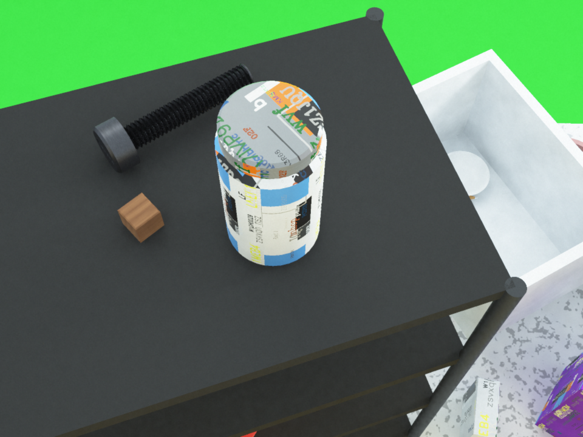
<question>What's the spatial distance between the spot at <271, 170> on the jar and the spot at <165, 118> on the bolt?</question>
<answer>It's about 16.7 cm.</answer>
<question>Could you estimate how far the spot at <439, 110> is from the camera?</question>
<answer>About 103.9 cm from the camera.</answer>
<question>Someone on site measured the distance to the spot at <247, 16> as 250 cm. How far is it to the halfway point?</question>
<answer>That comes to 125 cm.</answer>
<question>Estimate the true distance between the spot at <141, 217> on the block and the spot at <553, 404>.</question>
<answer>Straight line: 64.5 cm.</answer>
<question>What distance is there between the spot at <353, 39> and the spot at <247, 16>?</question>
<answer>It comes to 192.7 cm.</answer>
